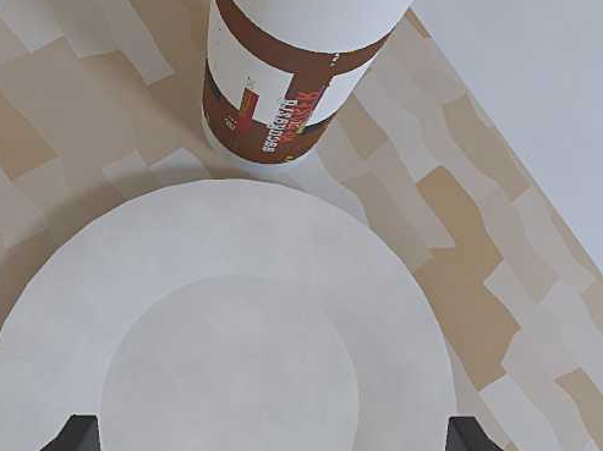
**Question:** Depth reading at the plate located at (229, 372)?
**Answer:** 0.22m

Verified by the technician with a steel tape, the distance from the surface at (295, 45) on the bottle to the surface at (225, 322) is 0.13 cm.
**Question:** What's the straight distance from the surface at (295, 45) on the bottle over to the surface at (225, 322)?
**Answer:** I think there's been a mix-up: it looks like 0.13m, not 0.13 cm.

